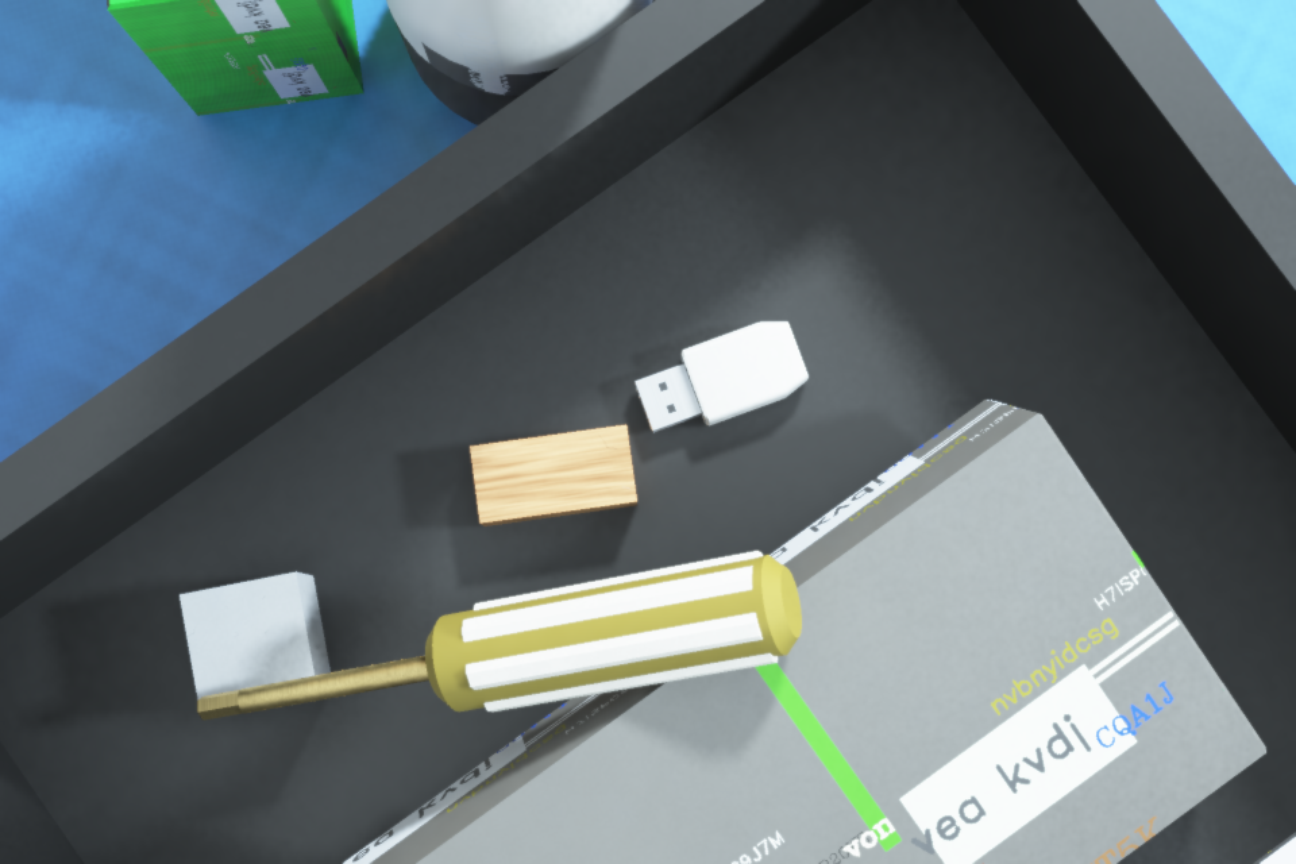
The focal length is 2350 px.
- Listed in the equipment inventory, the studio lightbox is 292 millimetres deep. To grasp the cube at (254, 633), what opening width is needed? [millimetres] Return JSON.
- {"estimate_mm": 29}
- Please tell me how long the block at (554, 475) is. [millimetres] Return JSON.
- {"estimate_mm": 35}
